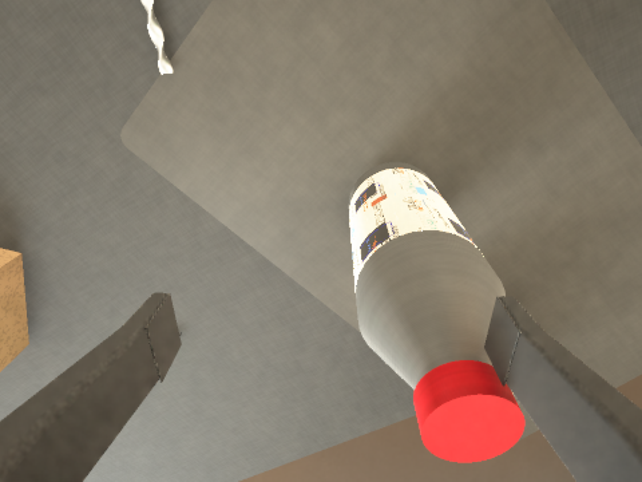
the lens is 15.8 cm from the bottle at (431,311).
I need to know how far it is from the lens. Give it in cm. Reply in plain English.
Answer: 15.8 cm.
